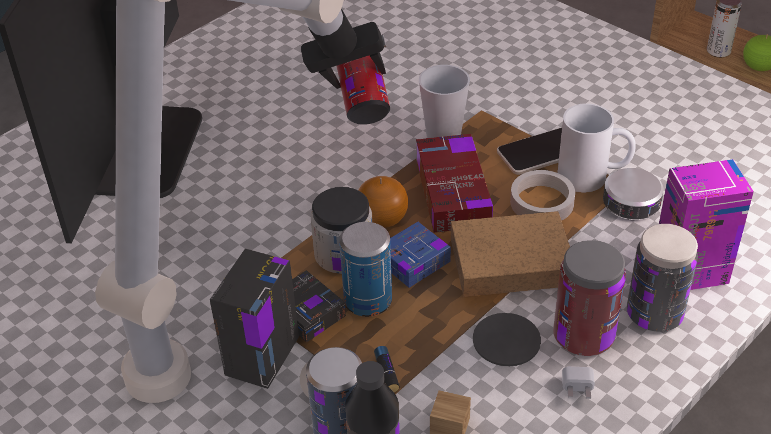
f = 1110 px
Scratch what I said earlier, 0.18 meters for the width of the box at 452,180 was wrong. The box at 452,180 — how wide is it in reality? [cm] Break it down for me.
Distance ≈ 163.4 cm
Opposite edges: (423, 187), (482, 173)
Size in pixels = √((482 - 423)² + (187 - 173)²) = 61 px
Real size = distance · size in pixels / focal length = 163.4 · 61 / 1110 = 9.0 cm
